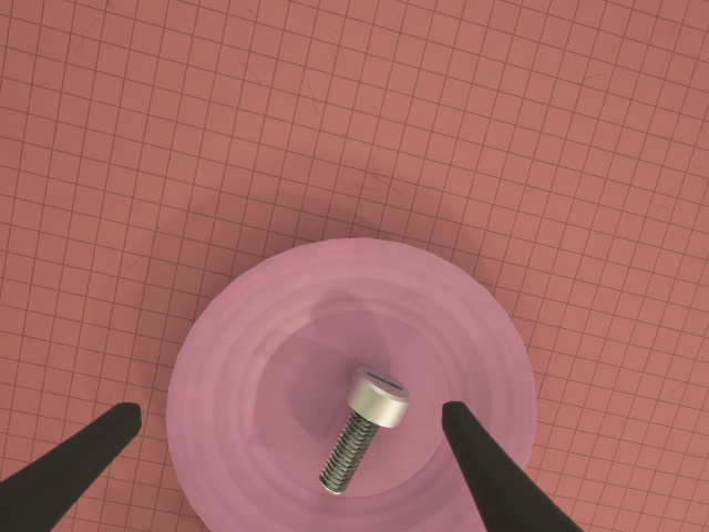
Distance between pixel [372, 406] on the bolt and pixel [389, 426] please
0.014 m
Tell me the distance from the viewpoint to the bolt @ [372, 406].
0.188 m
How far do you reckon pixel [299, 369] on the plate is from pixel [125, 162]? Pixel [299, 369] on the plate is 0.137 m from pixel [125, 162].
0.137 m
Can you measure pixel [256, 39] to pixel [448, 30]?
0.095 m
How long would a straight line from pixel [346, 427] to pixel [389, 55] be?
0.187 m
